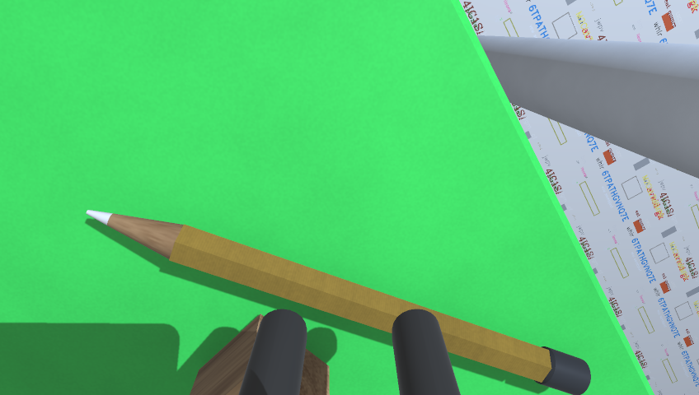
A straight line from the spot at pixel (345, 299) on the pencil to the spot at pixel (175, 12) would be 73 mm long.
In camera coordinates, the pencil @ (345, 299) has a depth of 105 mm.
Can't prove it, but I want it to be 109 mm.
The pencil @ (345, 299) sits 105 mm from the camera.
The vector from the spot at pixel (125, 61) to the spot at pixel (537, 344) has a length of 126 mm.
